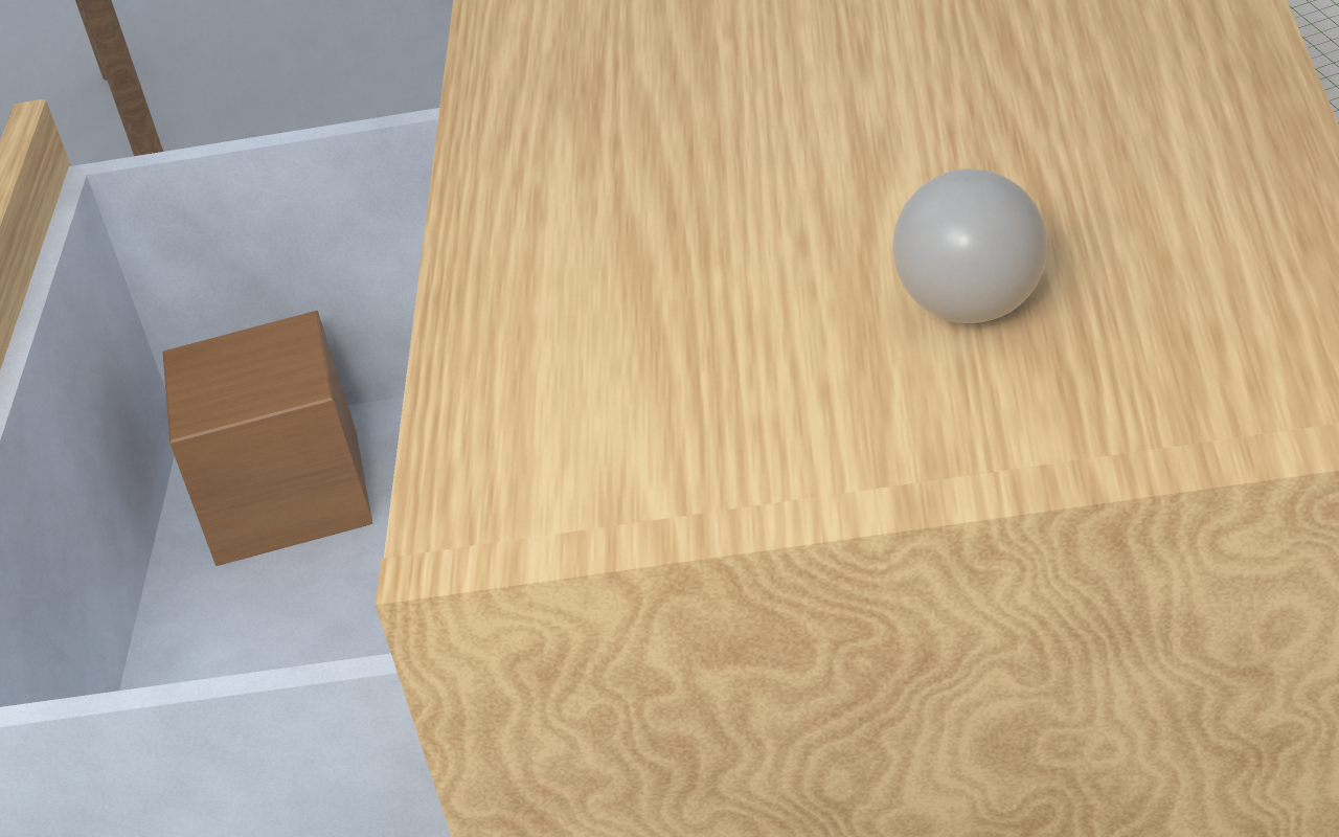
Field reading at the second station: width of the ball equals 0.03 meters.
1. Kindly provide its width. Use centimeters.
According to the information above, 3 cm.
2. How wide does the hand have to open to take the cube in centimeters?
4.9 cm wide.
